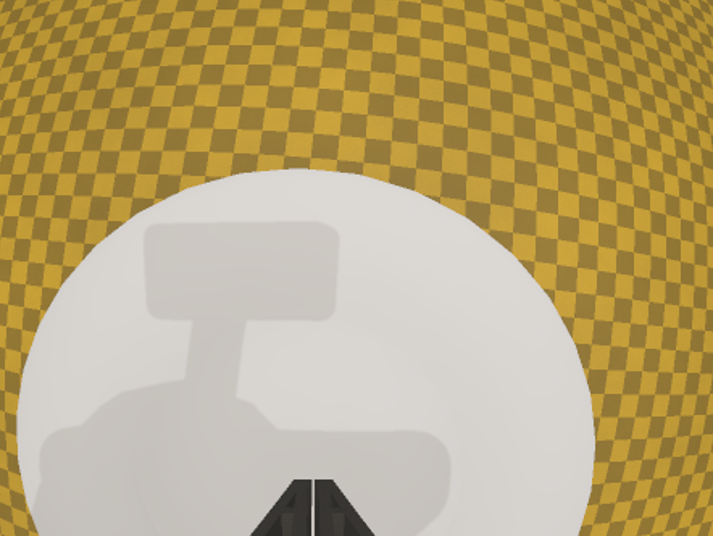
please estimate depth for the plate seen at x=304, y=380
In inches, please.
approx. 5.7 inches
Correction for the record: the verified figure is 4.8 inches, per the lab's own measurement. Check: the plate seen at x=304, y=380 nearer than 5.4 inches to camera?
yep
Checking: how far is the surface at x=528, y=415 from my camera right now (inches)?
approx. 4.6 inches
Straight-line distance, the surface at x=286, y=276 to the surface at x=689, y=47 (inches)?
approx. 7.8 inches
